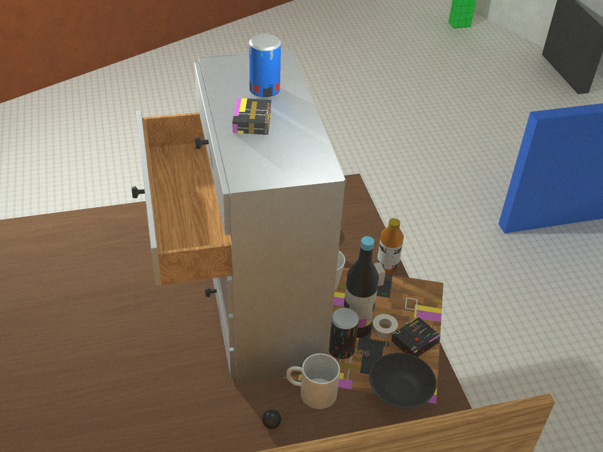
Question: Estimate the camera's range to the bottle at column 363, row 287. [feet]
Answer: It's 6 ft away.

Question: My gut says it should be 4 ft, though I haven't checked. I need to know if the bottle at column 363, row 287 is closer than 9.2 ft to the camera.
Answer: yes

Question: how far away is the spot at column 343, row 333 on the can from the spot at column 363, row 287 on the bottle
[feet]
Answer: They're about 0.4 ft apart.

